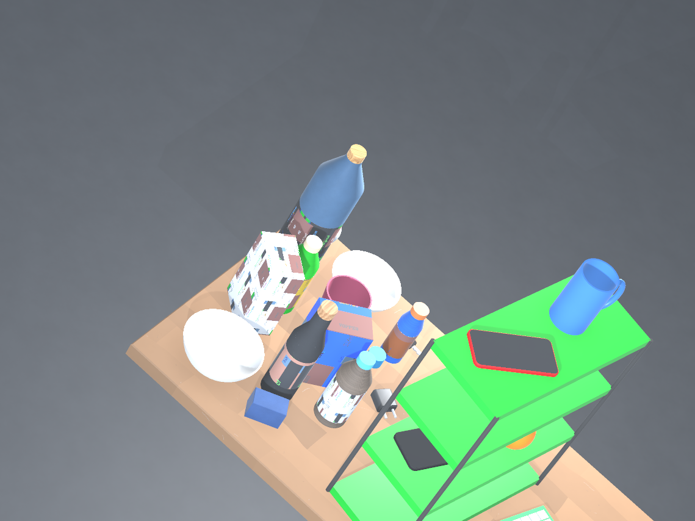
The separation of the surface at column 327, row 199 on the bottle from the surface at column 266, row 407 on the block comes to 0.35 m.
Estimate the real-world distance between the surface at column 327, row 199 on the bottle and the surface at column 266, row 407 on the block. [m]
0.35 m.
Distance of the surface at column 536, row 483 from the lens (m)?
4.41 m.
